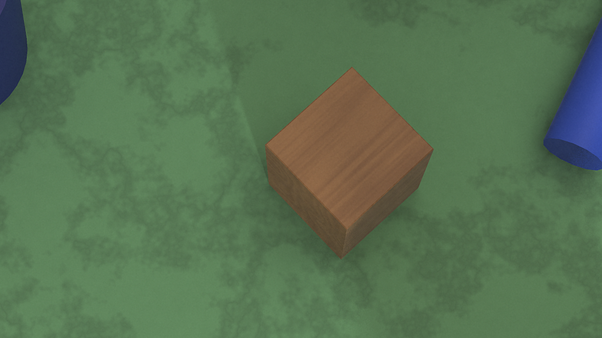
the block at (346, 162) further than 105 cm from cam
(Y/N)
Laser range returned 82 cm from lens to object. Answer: N
